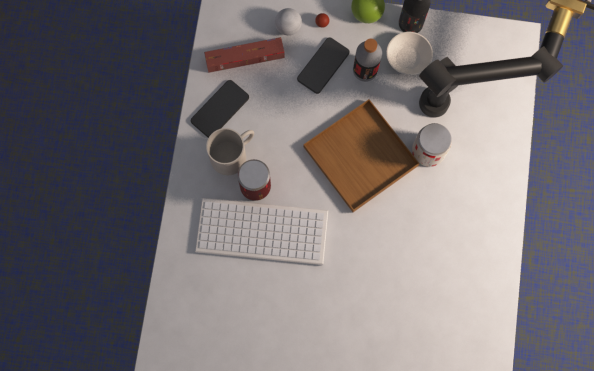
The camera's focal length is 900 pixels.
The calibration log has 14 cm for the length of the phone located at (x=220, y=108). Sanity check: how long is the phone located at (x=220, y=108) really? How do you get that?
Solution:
Physical size ≈ 14.0 cm (as stated)
Answer: 14.0 cm
